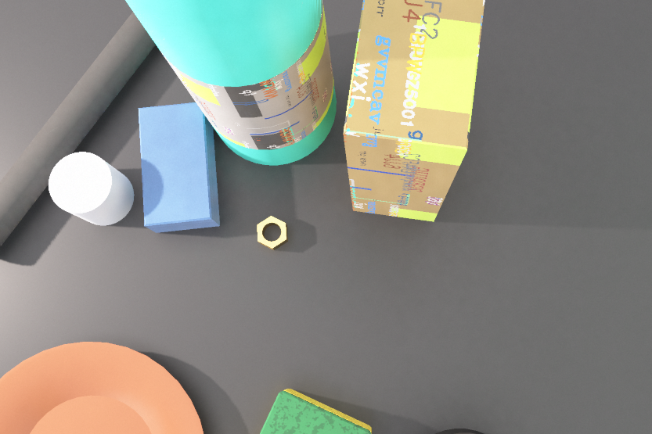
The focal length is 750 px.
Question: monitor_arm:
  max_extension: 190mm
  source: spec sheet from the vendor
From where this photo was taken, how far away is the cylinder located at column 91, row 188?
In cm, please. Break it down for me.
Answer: Real size ≈ 3.8 cm
Opposite edges: (78, 215), (105, 162)
Apparent size = √((105 − 78)² + (215 − 162)²) = 59 px
Distance from the camera = focal length × real size / apparent size = 750 × 3.8 / 59 = 48.3 cm
